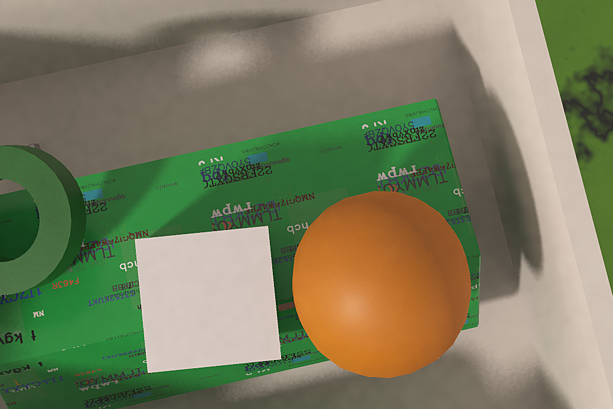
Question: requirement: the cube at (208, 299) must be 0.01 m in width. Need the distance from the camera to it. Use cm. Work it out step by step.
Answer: Real size ≈ 4.9 cm
Edge pixels: (141, 306), (274, 292)
Size in the image = sqrt((274 - 141)^2 + (306 - 292)^2) = 134 px
Focal length ≈ 2080 px
Depth = focal length * real size / size in the image = 2080 * 4.9 / 134 = 76.1 cm
